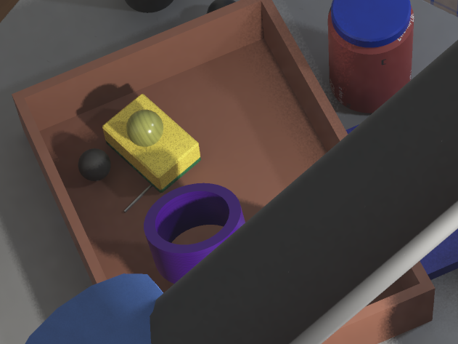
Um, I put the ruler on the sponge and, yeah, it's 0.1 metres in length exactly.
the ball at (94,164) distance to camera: 1.88 metres
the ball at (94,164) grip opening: 0.04 metres
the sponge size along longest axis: 0.1 metres
